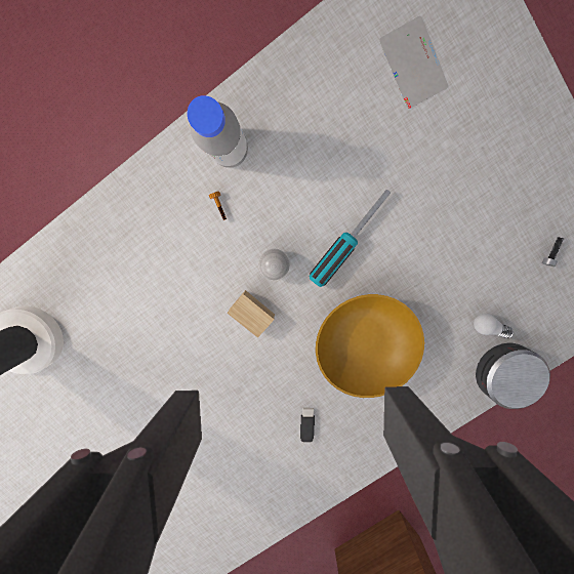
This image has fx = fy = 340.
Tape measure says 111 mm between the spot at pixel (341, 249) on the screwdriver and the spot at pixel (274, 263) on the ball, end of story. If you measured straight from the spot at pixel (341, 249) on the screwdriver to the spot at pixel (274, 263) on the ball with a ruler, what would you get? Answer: The segment joining the spot at pixel (341, 249) on the screwdriver and the spot at pixel (274, 263) on the ball has a length of 111 mm.
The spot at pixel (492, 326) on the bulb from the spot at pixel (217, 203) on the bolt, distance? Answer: Going straight from the spot at pixel (492, 326) on the bulb to the spot at pixel (217, 203) on the bolt covers 493 mm.
